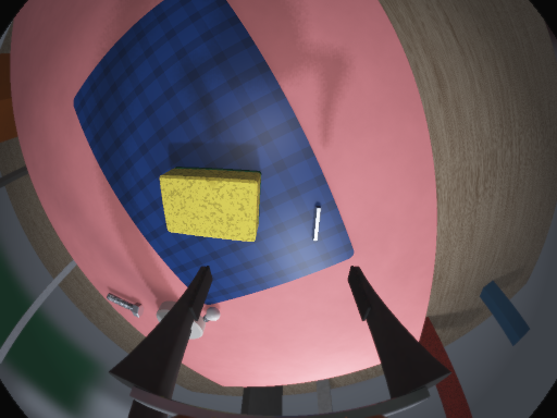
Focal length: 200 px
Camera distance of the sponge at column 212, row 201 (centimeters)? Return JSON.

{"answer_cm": 17}

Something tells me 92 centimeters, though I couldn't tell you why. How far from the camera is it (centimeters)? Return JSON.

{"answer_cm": 17}

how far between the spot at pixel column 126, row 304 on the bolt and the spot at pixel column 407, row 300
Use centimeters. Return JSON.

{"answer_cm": 52}

